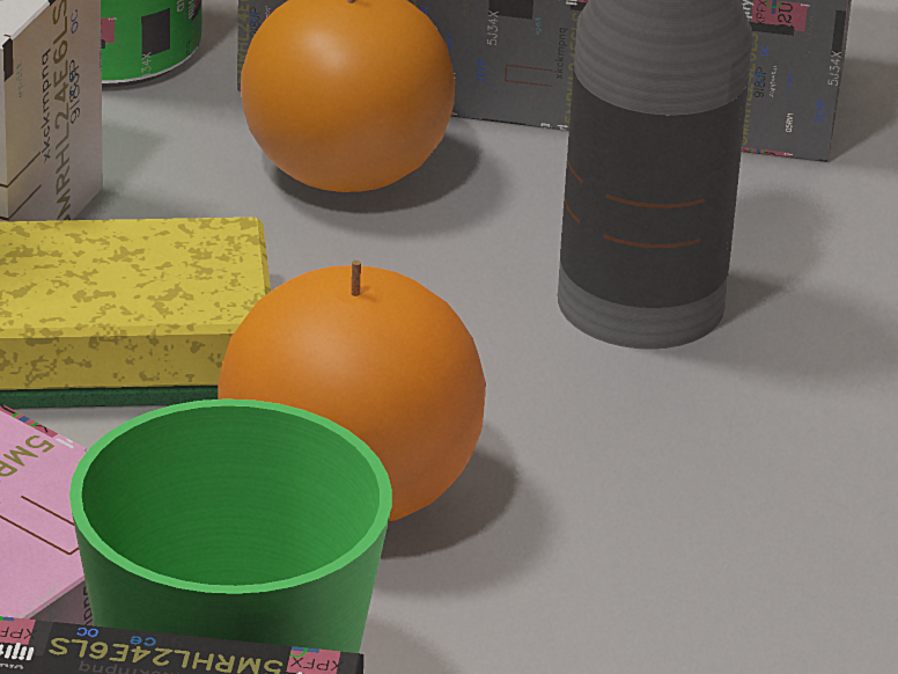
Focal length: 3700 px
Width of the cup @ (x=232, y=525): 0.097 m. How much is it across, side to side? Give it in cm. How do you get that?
Actual span = 9.7 cm (from the question)
There's nothing to calculate: the width is 9.7 cm.
